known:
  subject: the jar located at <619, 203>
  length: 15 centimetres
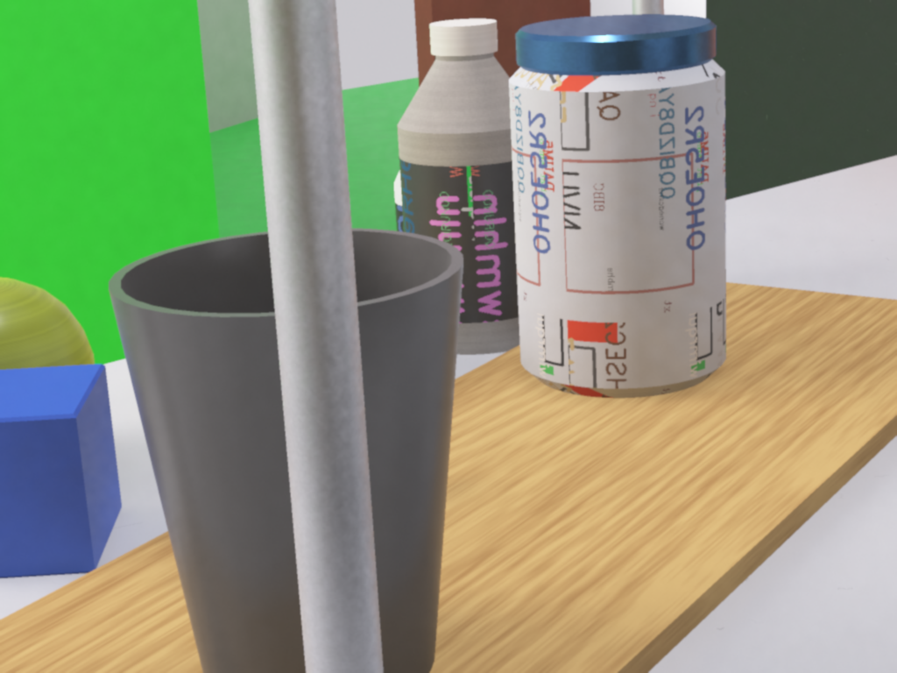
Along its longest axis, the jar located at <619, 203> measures 15 centimetres.
